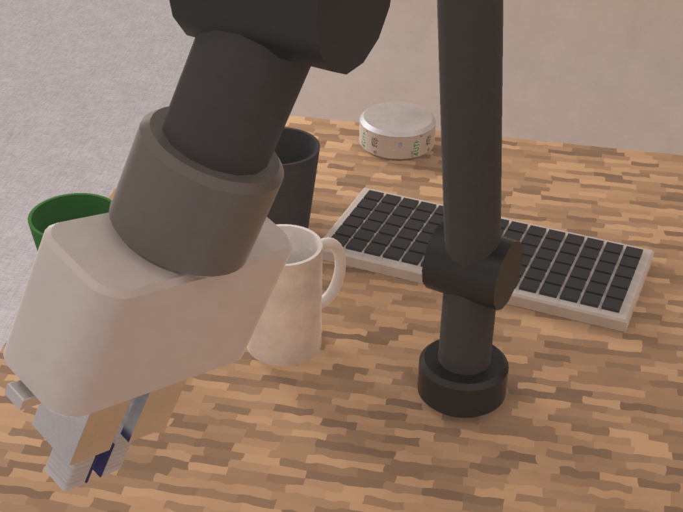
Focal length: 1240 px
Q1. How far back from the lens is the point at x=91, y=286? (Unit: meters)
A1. about 0.446m

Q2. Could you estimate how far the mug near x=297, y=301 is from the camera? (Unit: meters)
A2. about 1.024m

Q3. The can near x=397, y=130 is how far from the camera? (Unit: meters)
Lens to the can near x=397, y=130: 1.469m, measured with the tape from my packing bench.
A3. 1.469m

